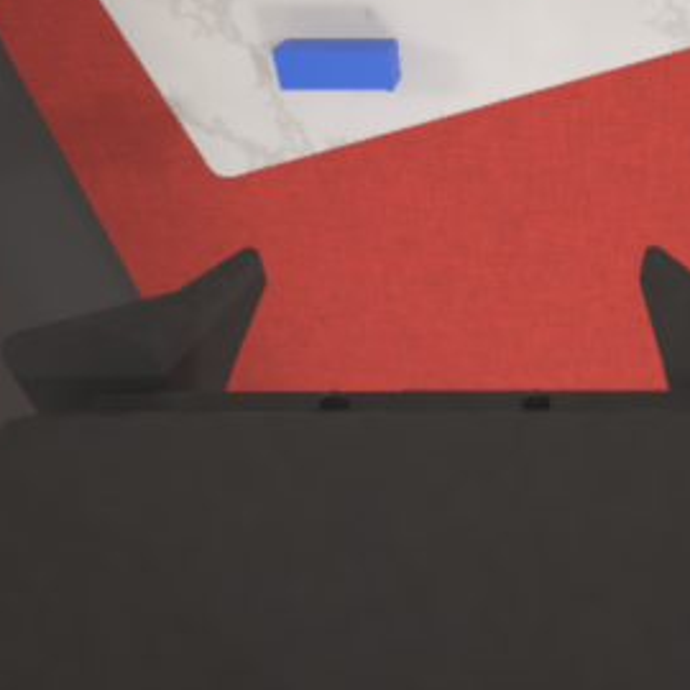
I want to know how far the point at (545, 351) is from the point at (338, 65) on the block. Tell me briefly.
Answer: Straight line: 318 mm.
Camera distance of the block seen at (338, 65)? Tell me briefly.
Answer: Looks like 329 mm.
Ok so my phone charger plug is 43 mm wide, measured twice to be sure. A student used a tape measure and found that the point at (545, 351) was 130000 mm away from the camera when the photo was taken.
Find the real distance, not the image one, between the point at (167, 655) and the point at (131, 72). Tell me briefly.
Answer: About 425 mm.
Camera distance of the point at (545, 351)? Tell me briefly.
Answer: 130000 mm can't be right. It looks like about 500 mm.
